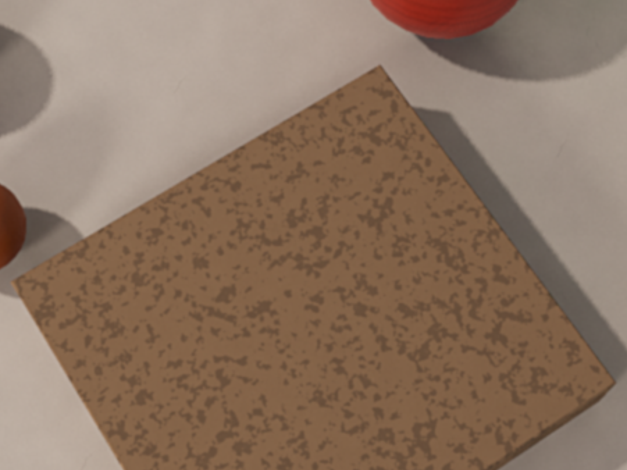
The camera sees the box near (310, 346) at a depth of 47 cm.
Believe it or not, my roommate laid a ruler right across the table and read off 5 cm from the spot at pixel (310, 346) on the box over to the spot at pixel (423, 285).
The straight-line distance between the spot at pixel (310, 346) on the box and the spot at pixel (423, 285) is 5 cm.
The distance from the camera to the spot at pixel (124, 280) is 48 cm.
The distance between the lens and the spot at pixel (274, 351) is 47 cm.
